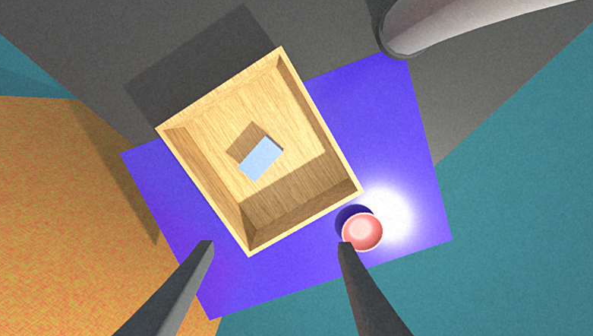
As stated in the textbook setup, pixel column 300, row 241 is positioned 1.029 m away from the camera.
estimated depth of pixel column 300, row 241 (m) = 1.029
